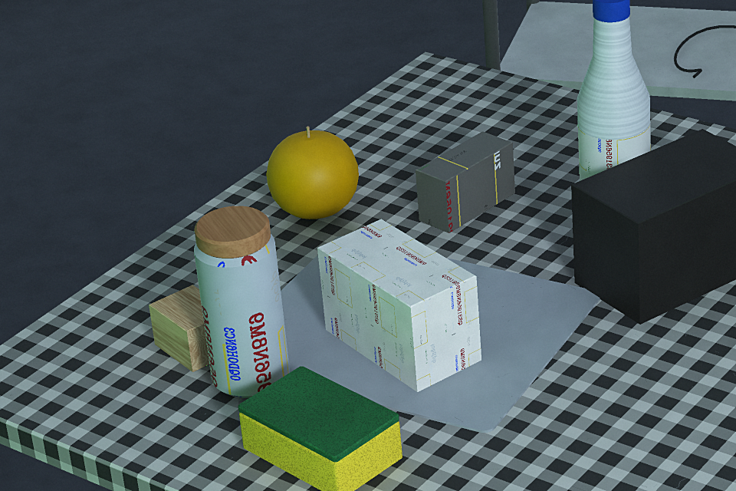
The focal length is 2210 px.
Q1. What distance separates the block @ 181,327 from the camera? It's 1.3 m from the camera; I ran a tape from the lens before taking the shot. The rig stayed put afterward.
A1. 1.3 m

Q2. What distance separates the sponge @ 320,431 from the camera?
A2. about 1.2 m

